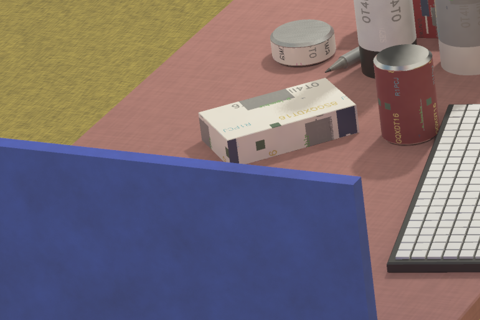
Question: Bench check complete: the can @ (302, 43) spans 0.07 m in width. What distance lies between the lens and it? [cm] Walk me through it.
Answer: Real span = 7.0 cm, as given
Edge pixels: (271, 47), (334, 39)
Apparent span = √((334 - 271)² + (47 - 39)²) = 64 px
Focal length ≈ 3810 px
Depth = focal length × real span / apparent span = 3810 × 7.0 / 64 = 416.7 cm
